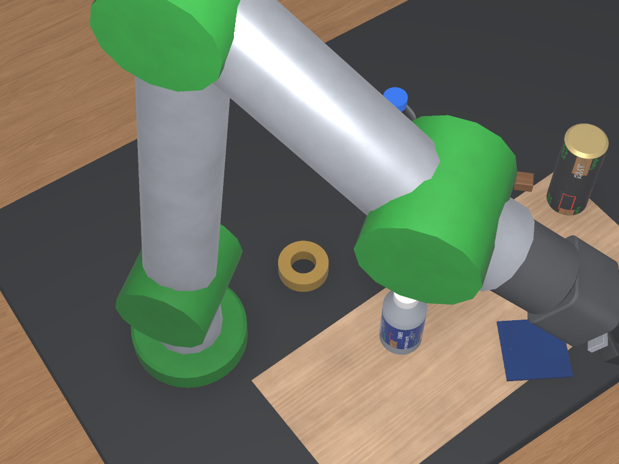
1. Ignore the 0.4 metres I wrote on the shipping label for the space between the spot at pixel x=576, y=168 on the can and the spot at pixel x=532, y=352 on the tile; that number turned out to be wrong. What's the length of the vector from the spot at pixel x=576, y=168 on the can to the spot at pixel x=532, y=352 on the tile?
About 0.23 metres
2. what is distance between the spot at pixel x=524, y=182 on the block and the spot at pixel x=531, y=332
About 0.21 metres
